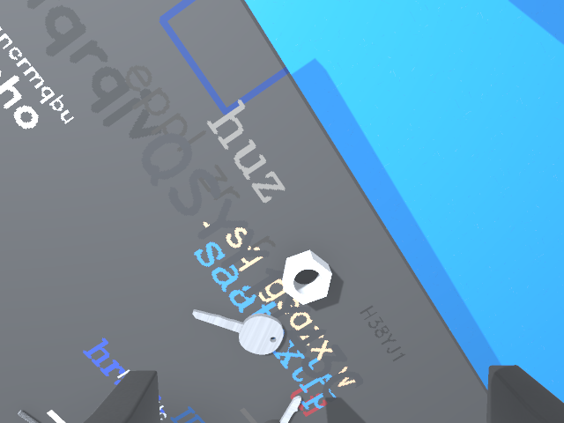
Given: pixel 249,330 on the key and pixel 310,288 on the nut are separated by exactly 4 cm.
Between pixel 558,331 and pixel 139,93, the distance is 95 cm.
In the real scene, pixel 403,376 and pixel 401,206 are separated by 55 cm, point to point.
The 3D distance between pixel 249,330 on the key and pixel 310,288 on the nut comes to 4 cm.
